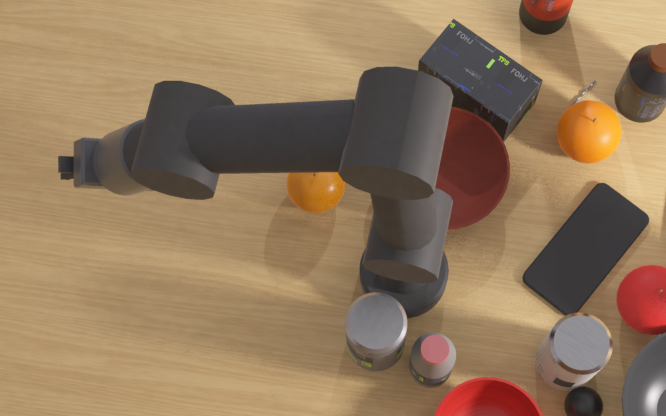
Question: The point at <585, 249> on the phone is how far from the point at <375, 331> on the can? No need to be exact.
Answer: 0.3 metres

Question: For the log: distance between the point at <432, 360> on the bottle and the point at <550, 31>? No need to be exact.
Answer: 0.5 metres

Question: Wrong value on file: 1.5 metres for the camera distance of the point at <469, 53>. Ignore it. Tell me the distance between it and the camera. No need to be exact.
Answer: 1.4 metres

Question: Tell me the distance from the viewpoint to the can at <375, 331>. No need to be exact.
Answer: 1.3 metres

